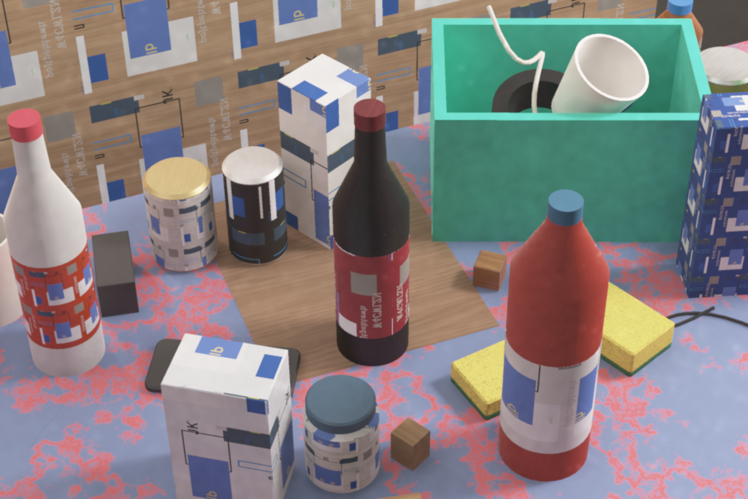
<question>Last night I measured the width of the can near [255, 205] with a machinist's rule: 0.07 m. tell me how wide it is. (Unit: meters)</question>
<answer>0.07 m wide.</answer>
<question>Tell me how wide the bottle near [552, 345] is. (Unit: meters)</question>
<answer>0.09 m wide.</answer>
